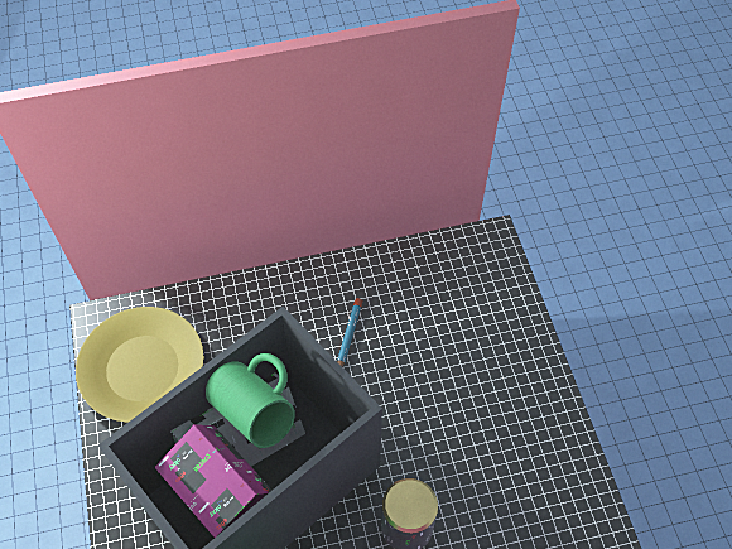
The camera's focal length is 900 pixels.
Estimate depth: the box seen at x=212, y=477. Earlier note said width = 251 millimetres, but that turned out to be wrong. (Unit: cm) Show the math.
Actual size ≈ 12.4 cm
Endpoints: (180, 440), (243, 514)
Size in pixels = √((243 − 180)² + (514 − 440)²) = 97 px
Depth = focal length × actual size ÷ size in pixels = 900 × 12.4 ÷ 97 = 115.1 cm
